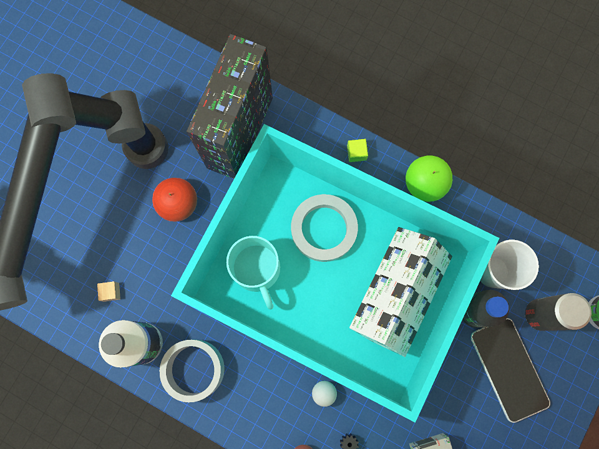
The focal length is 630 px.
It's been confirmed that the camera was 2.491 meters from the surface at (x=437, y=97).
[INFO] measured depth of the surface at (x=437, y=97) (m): 2.491
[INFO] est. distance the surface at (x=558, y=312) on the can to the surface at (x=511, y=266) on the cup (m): 0.188
